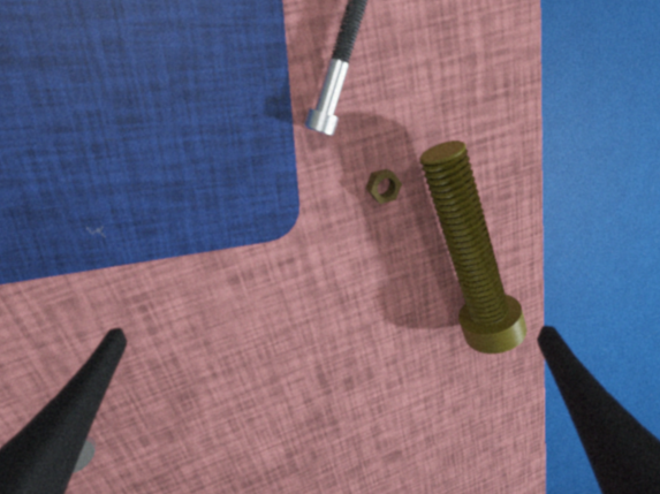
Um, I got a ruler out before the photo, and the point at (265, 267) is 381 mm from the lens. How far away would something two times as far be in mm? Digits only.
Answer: 762
